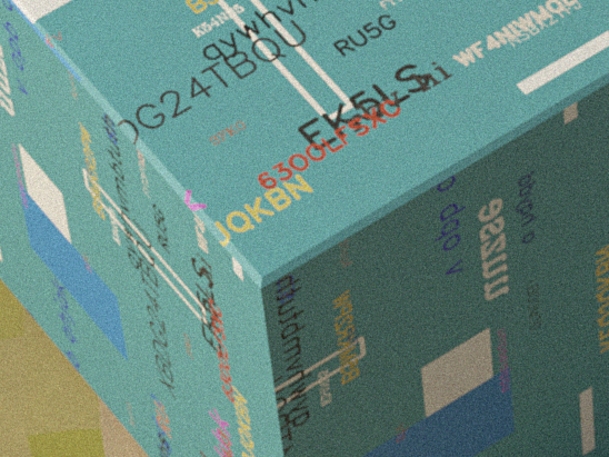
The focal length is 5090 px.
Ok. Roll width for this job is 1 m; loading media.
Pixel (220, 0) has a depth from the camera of 0.628 m.
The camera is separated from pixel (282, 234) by 0.606 m.
